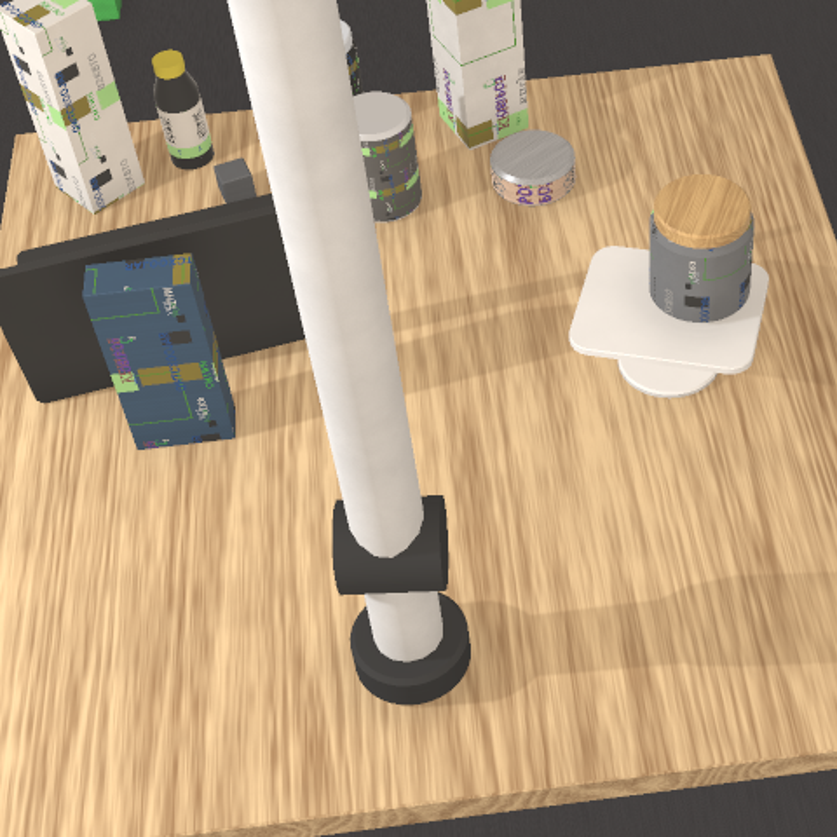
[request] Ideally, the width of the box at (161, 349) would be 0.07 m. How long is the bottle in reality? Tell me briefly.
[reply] The longest visible dimension of the bottle is 0.13 m.
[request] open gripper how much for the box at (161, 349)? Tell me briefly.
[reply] The box at (161, 349) has a width of 0.09 m.
